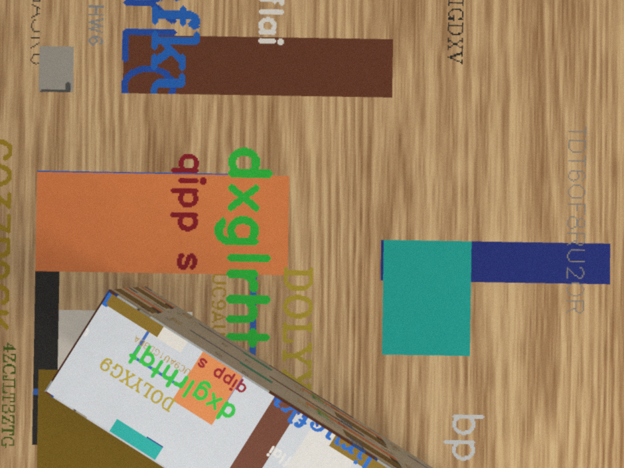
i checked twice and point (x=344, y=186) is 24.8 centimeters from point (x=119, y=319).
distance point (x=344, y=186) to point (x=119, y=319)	24.8 centimeters.
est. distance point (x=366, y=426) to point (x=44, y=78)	21.3 centimeters.
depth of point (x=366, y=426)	96.2 centimeters.
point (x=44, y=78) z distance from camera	97.4 centimeters.
